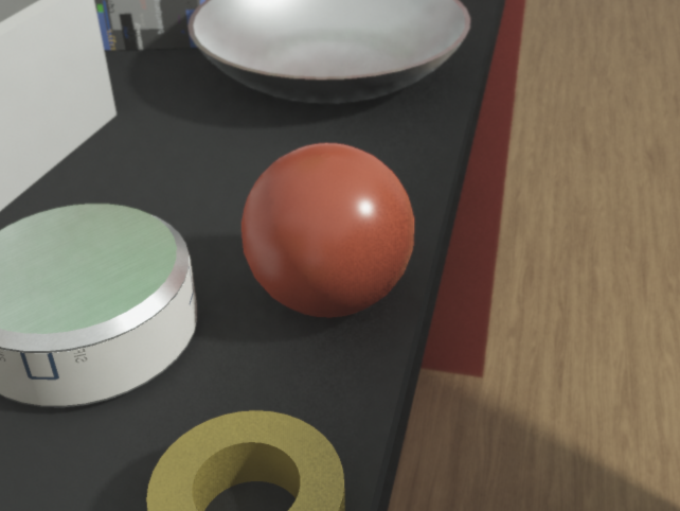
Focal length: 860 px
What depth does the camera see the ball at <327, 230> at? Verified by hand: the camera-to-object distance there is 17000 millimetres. Roughly 300 millimetres. The 17000 millimetres figure must have the wrong number or unit.
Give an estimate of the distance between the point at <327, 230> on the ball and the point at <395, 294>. Approximately 65 millimetres.
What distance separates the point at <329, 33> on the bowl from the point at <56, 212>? Approximately 267 millimetres.
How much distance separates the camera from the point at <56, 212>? Approximately 344 millimetres.
